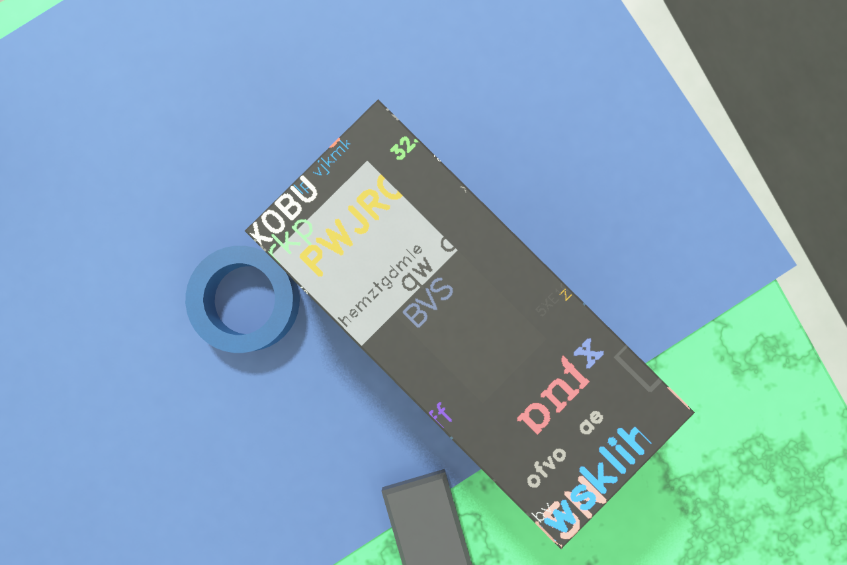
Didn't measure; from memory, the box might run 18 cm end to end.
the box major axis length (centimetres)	15.6
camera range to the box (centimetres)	27
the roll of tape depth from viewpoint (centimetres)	34.9
